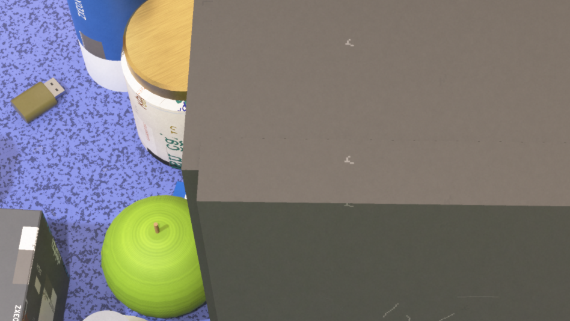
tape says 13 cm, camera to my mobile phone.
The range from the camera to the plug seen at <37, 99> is 91 cm.
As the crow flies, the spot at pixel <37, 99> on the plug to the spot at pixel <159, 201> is 15 cm.
